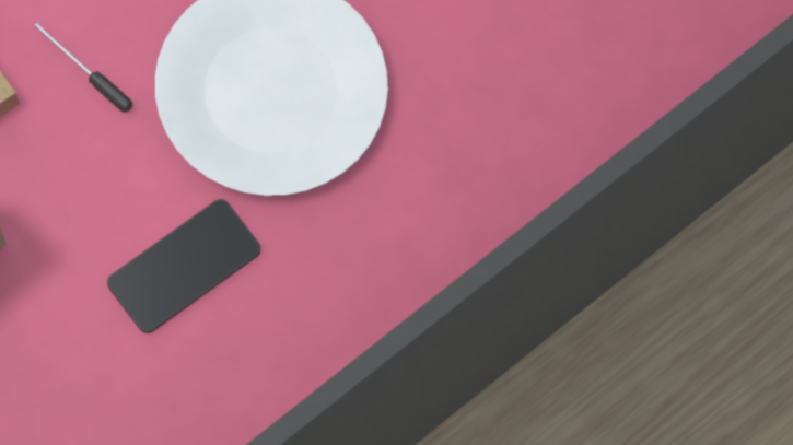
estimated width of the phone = 7 cm
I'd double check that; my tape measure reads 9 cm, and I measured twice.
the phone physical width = 9 cm
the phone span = 19 cm
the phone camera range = 289 cm
